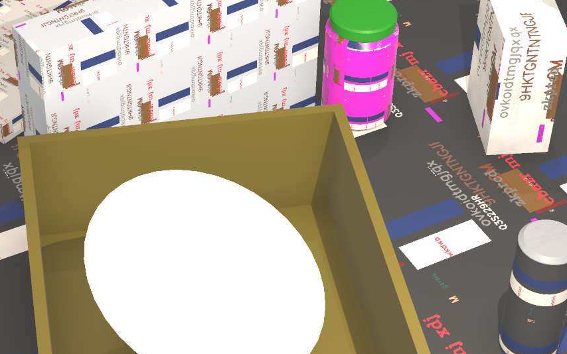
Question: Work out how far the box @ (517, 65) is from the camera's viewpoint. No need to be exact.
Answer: 143 centimeters.

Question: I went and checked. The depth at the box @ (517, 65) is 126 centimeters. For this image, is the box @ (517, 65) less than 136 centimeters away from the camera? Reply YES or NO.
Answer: YES.

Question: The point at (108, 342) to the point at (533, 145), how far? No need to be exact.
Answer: 43 centimeters.

